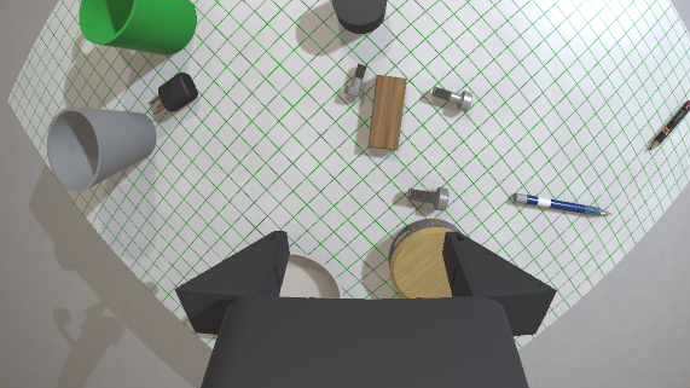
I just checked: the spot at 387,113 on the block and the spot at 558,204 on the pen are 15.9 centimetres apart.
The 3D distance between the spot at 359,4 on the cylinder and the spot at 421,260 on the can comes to 18.4 centimetres.
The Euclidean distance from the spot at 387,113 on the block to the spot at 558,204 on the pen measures 15.9 centimetres.
